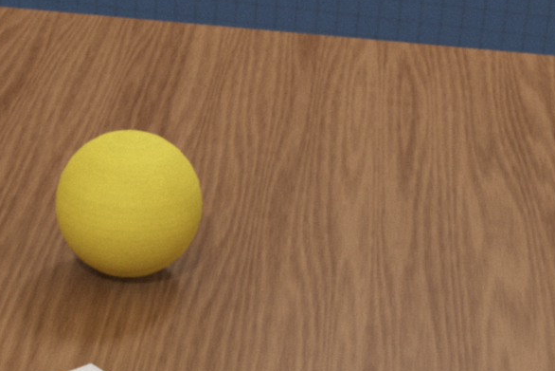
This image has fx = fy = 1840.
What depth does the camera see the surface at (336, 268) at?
About 21.9 in.
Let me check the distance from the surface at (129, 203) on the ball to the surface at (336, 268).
About 3 in.
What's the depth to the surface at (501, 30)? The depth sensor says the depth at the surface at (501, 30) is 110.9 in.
110.9 in.
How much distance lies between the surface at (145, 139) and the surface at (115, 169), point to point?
About 0.6 in.
